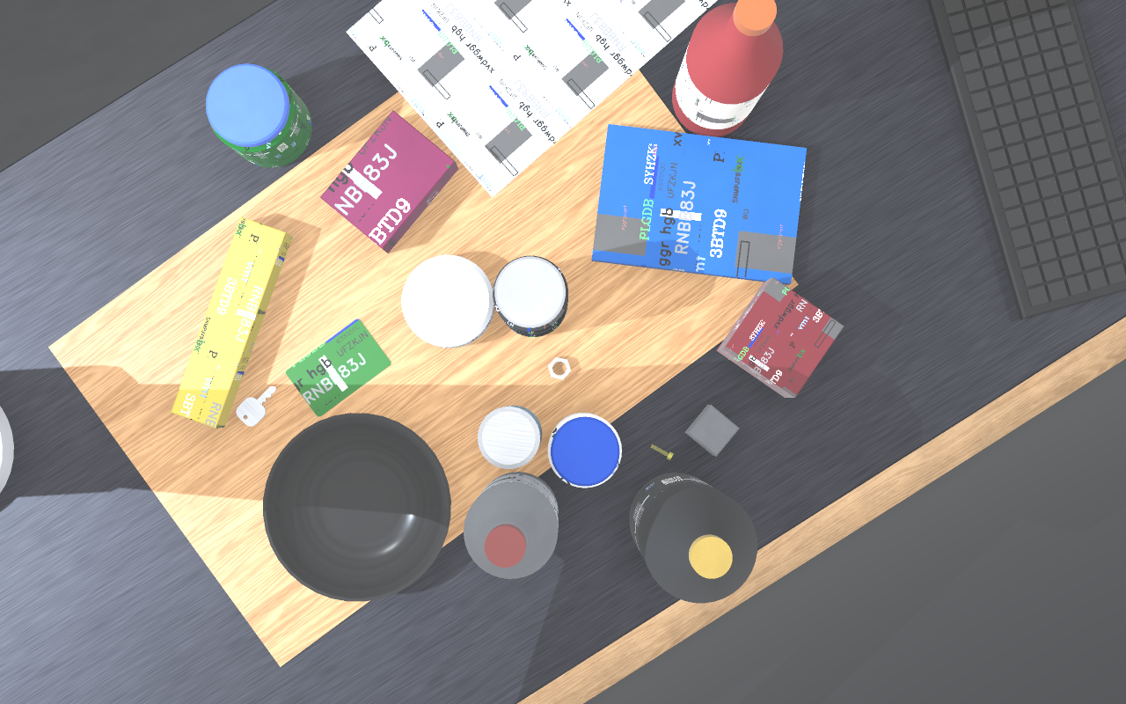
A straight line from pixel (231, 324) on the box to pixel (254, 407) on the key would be 8.4 cm long.
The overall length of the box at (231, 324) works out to 18.9 cm.
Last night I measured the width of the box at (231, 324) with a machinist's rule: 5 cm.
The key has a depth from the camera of 132.4 cm.
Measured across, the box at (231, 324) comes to 5 cm.
